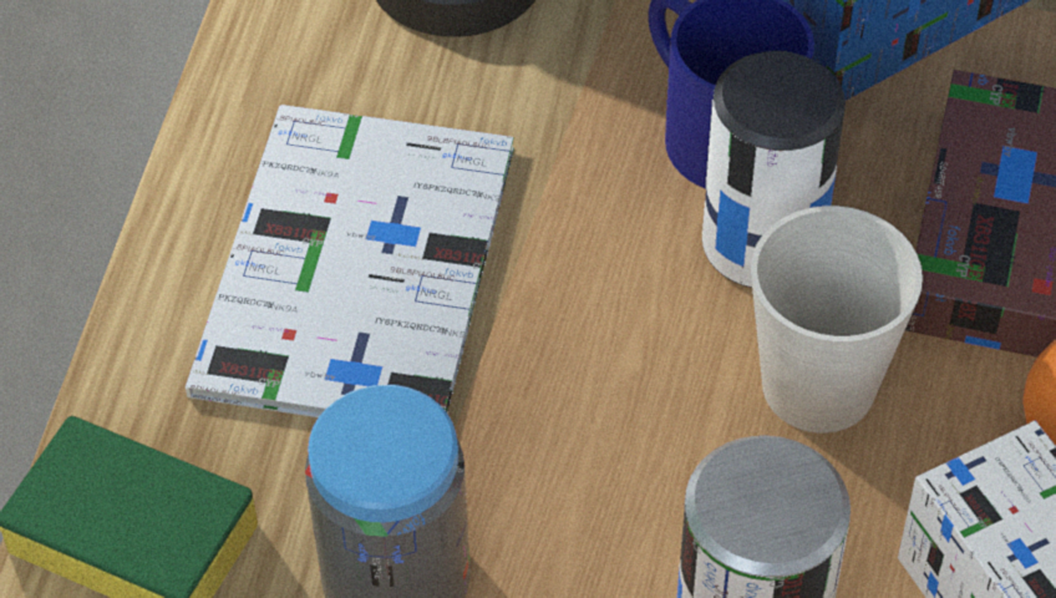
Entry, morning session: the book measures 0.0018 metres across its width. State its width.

It looks closer to 0.136 metres, so I'd double-check that 0.0018 metres.

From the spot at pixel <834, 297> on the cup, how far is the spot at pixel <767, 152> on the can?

Roughly 0.092 metres

